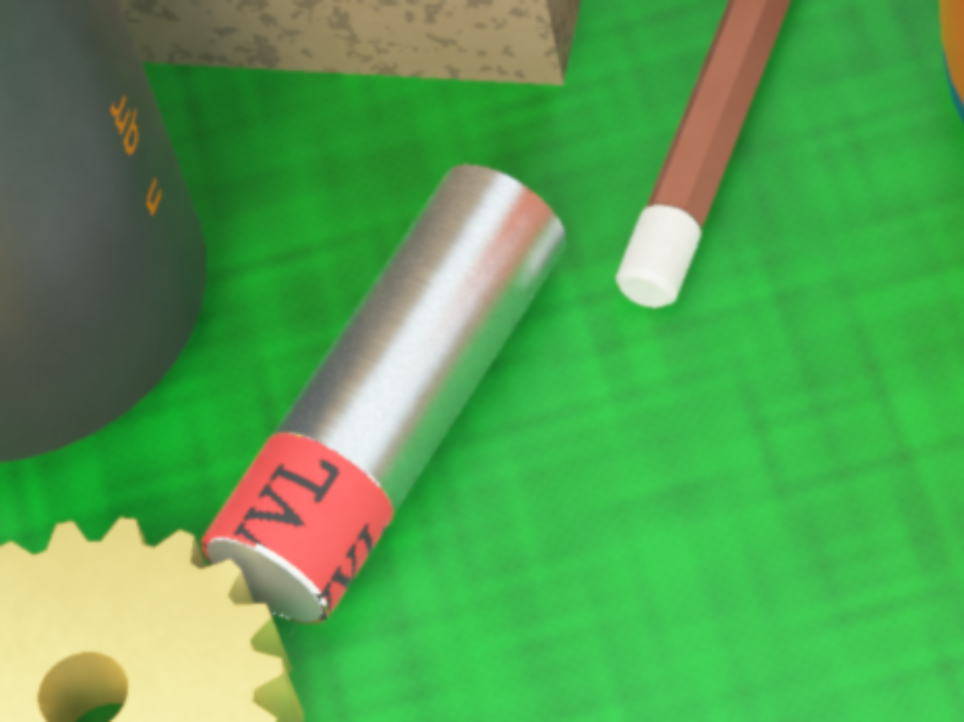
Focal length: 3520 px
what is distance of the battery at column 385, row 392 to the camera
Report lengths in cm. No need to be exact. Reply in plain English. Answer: The depth is 50 centimetres.
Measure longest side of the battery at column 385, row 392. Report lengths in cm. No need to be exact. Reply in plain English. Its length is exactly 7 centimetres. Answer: 7 centimetres end to end.
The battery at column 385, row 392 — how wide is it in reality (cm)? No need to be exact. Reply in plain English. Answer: 2 centimetres
